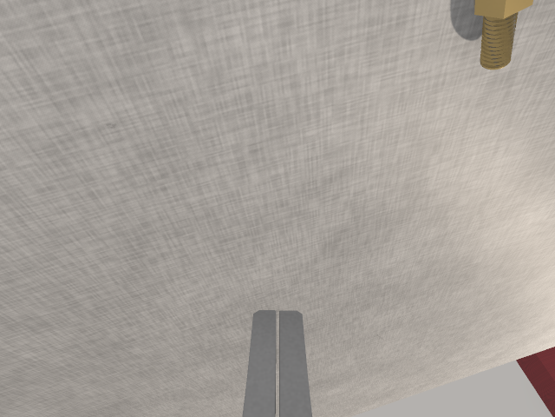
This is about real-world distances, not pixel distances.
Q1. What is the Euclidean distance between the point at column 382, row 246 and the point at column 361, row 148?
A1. 9.2 cm.

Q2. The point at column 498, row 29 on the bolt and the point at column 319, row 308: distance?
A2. 21.1 cm.

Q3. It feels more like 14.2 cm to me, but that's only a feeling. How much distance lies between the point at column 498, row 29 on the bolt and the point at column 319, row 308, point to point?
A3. 21.1 cm.

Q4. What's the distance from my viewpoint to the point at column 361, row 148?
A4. 16.8 cm.

